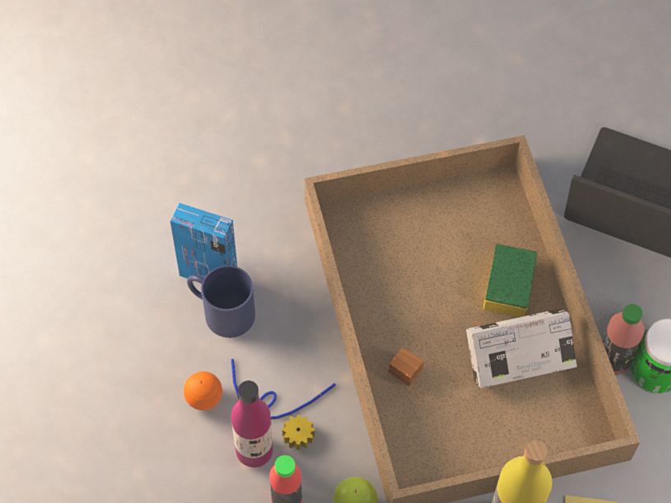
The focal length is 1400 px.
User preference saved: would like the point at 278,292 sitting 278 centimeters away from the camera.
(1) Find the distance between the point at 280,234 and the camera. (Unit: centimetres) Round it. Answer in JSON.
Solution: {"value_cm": 246}
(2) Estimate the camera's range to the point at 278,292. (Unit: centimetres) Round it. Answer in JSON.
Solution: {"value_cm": 240}
